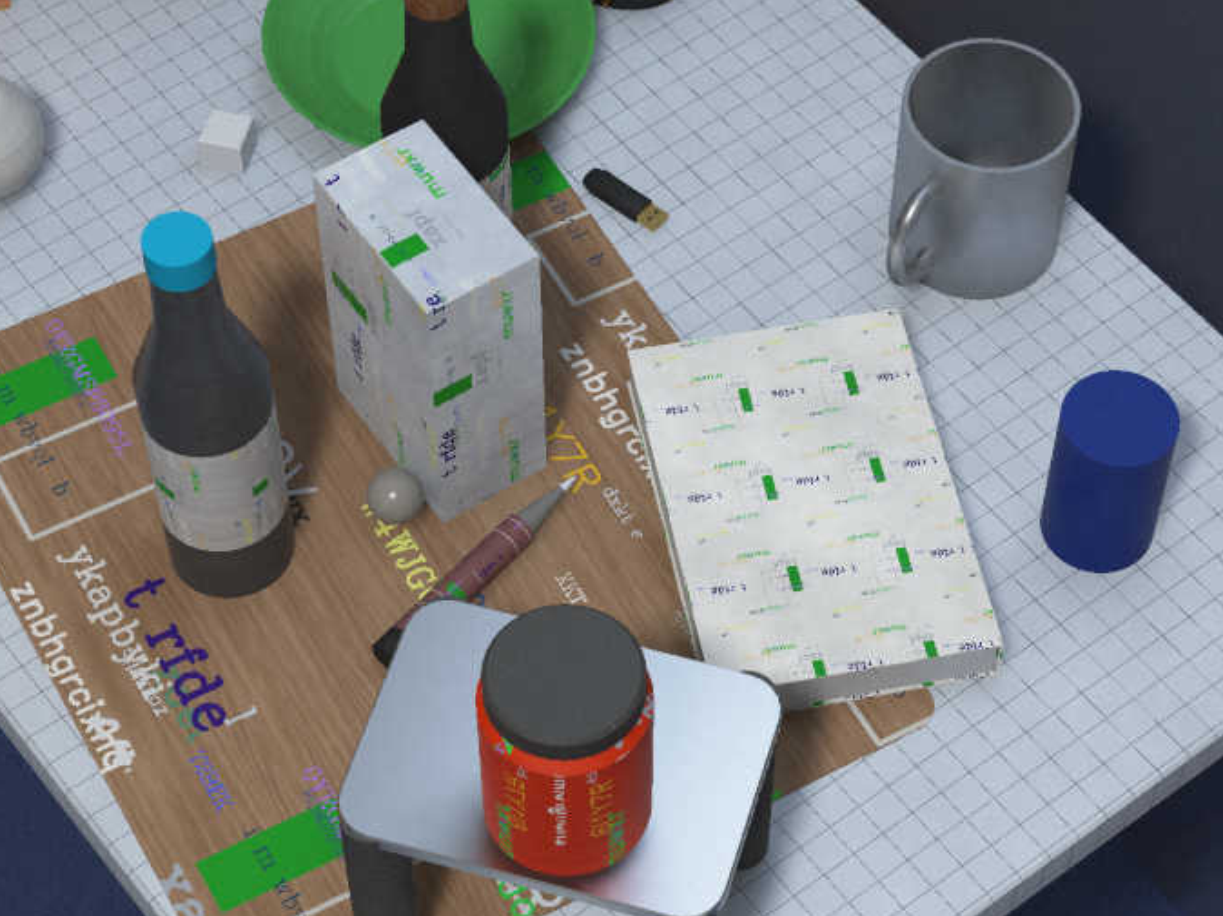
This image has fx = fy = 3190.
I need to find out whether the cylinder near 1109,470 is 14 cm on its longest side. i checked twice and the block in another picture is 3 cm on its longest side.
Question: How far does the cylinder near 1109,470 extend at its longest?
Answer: 10 cm

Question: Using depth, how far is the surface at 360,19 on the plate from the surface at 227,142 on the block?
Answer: 12 cm

